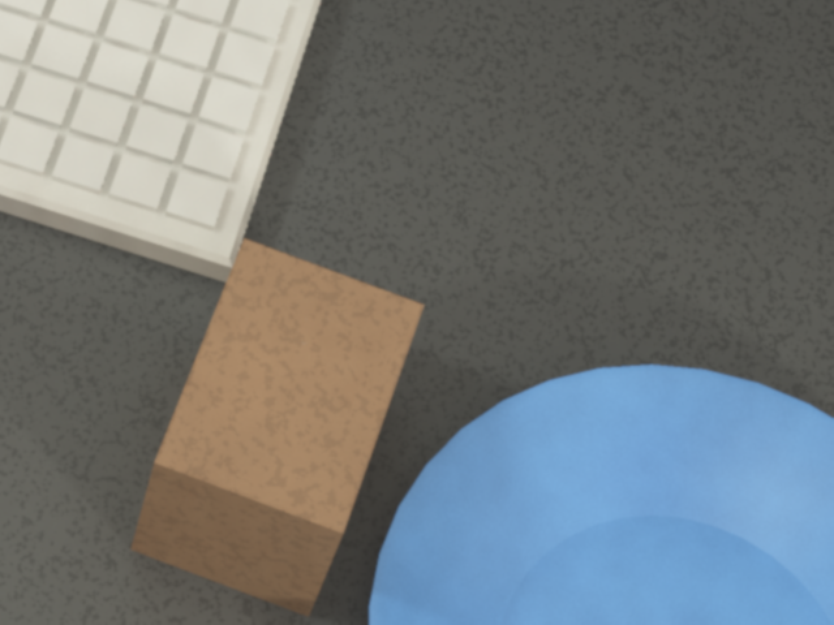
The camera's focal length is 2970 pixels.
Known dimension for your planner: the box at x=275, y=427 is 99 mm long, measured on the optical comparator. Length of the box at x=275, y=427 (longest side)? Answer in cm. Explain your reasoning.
True span ≈ 9.9 cm (from the question)
No estimate is needed, so the answer is 9.9 cm.
